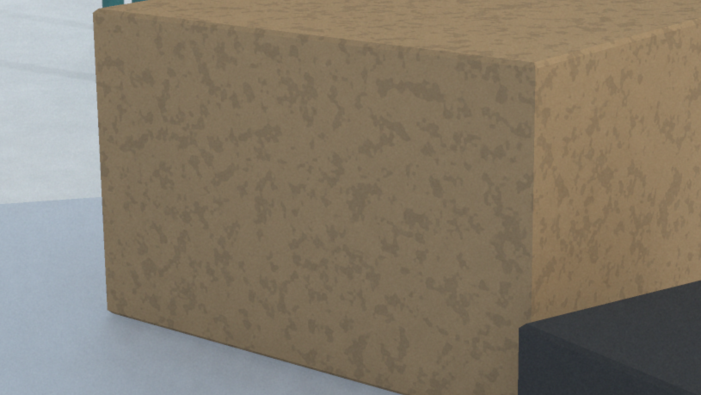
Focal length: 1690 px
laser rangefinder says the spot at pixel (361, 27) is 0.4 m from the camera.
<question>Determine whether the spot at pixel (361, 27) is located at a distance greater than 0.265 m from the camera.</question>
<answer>Yes.</answer>
